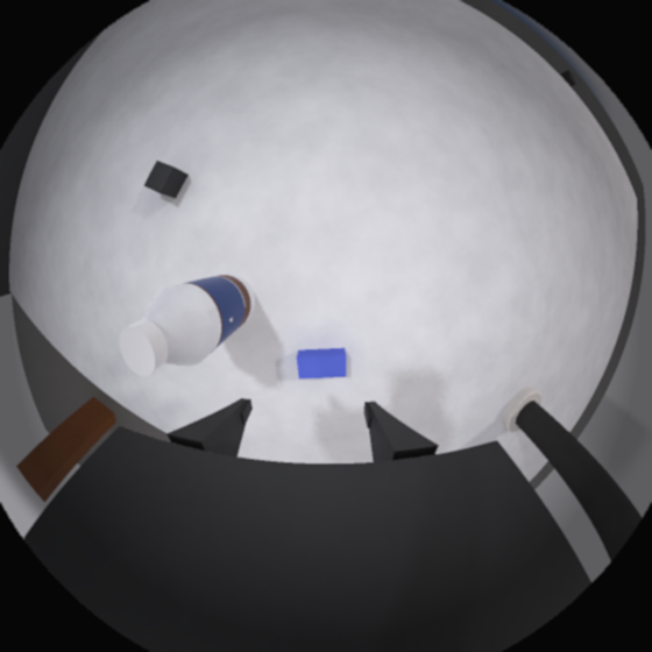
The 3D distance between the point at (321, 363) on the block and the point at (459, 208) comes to 23.5 cm.
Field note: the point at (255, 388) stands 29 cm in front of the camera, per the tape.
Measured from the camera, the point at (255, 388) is 29 cm away.
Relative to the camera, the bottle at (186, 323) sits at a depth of 13.3 cm.
